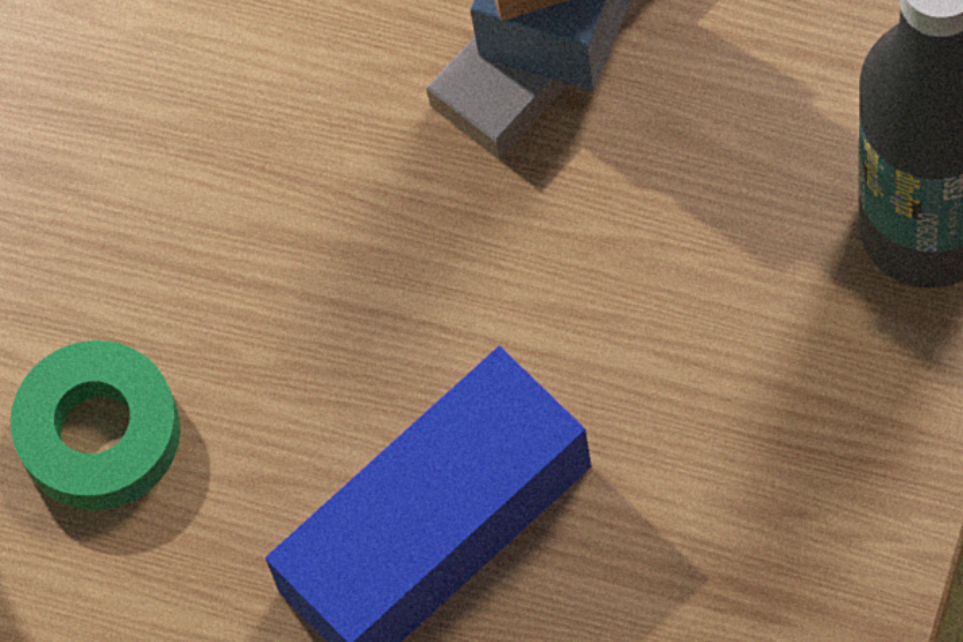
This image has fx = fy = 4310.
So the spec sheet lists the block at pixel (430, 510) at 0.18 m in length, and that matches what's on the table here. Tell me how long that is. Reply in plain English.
It's 0.18 m, as stated.
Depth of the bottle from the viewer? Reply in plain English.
That's 2.22 m.
